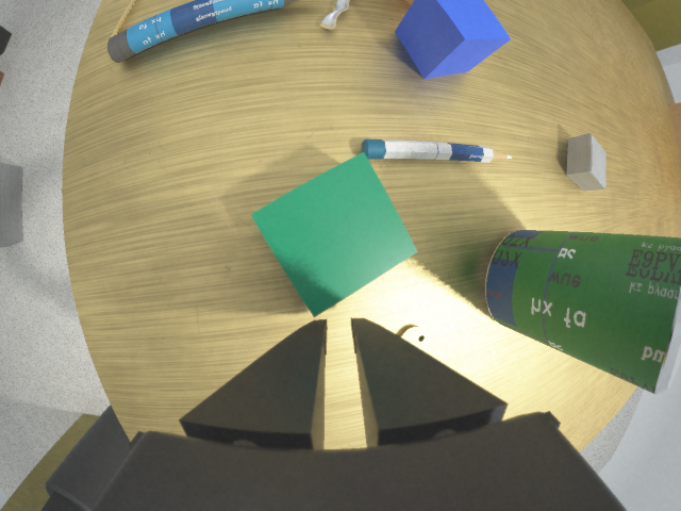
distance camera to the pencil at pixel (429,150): 0.128 m
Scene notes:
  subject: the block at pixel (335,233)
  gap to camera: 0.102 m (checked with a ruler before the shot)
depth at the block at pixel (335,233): 0.102 m
